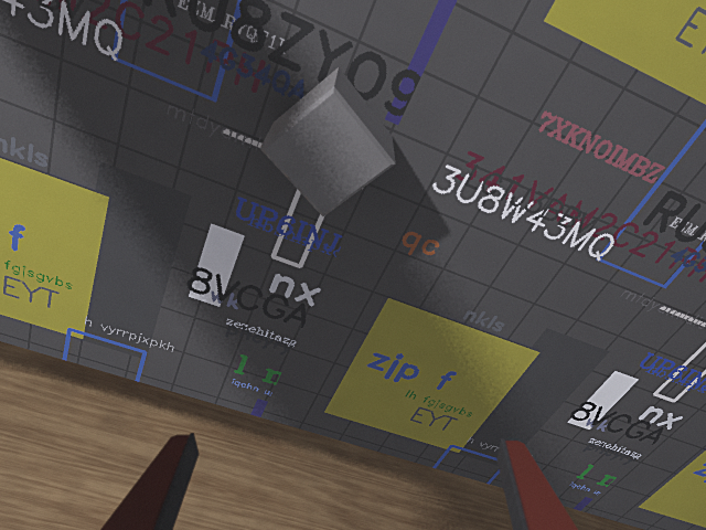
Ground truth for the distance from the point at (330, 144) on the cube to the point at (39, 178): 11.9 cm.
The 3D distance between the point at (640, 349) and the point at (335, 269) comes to 14.5 cm.
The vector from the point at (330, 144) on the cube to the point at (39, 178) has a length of 11.9 cm.
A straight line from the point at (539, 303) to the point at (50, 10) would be 21 cm long.
